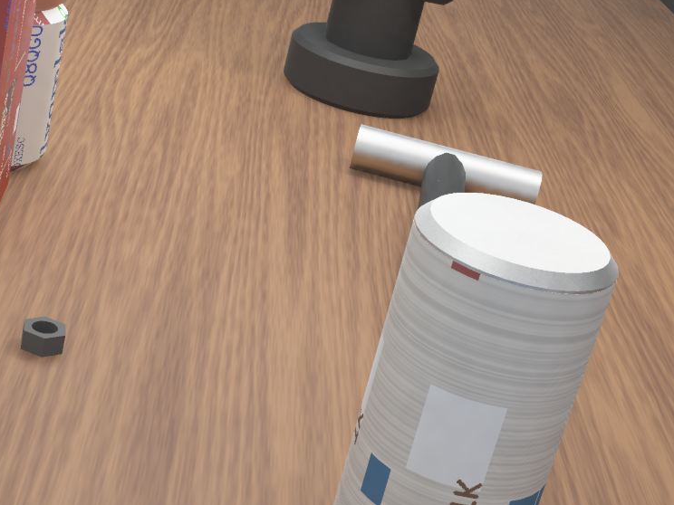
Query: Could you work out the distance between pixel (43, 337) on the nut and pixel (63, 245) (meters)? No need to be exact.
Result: Approximately 0.11 m.
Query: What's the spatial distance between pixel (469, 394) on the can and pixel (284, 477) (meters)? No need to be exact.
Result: Approximately 0.11 m.
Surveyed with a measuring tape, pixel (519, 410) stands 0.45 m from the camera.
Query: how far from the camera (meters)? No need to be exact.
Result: 0.45 m.
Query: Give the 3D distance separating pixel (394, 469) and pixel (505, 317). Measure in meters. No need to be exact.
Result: Approximately 0.07 m.
